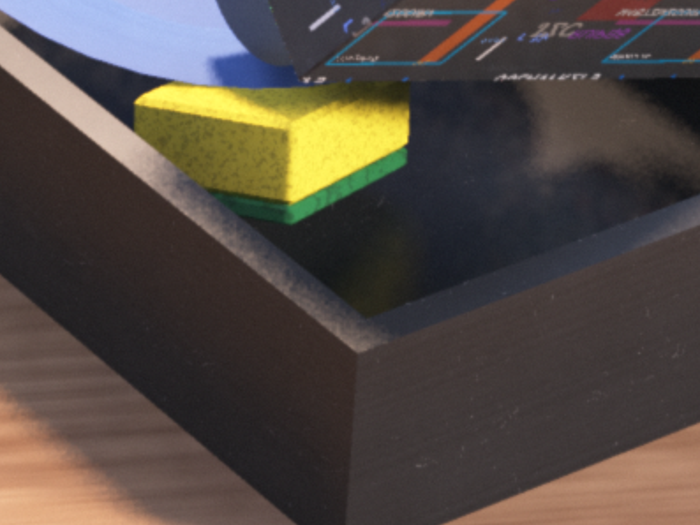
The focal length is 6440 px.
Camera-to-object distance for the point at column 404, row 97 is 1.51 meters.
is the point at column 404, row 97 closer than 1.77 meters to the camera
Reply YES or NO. YES
